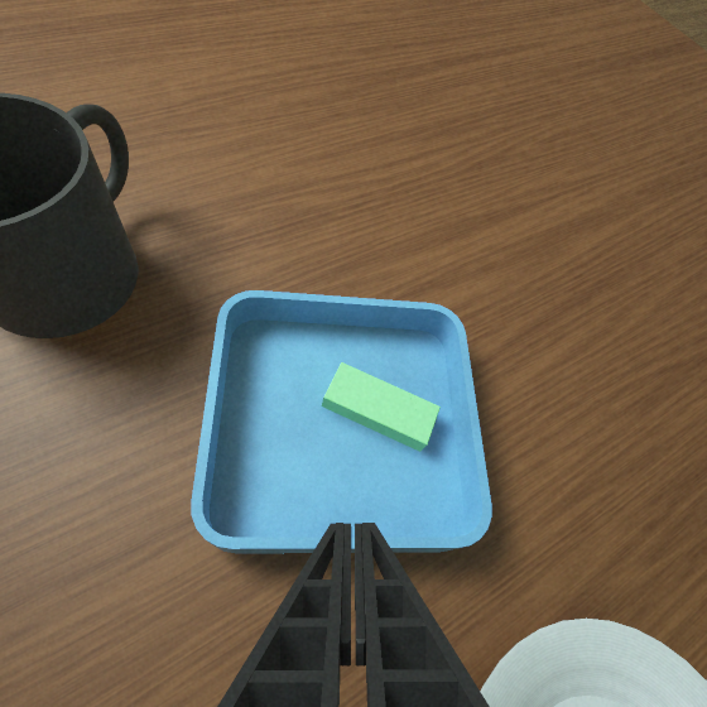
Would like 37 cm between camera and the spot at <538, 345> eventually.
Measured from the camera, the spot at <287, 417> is 25.5 cm away.
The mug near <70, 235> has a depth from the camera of 21.2 cm.
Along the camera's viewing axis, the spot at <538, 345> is 30.8 cm out.
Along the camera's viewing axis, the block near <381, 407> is 25.1 cm out.
